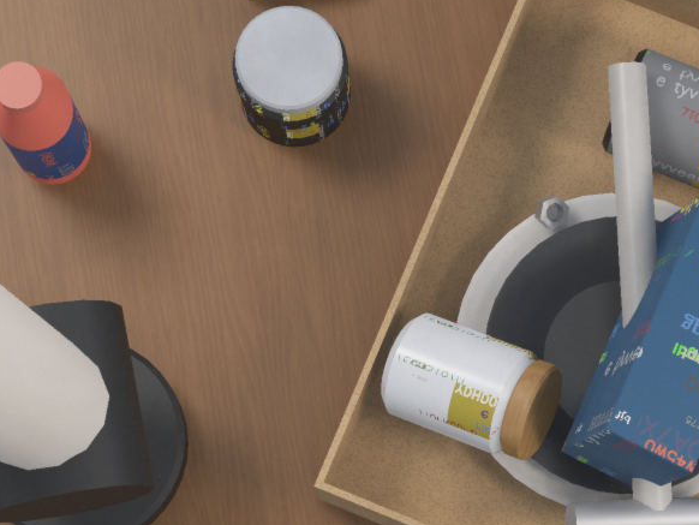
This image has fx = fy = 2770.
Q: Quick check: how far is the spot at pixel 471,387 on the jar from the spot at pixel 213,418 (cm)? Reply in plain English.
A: It comes to 20 cm.
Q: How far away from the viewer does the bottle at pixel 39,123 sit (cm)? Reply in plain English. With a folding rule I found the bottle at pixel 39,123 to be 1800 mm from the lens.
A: 180 cm, as you mentioned.
